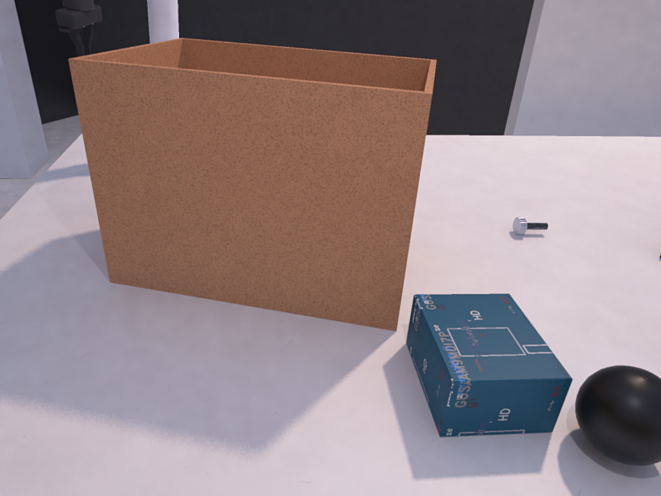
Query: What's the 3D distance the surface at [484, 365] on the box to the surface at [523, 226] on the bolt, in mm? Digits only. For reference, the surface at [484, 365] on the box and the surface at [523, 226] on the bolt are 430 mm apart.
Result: 430
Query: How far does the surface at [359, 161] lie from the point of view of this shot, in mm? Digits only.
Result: 481
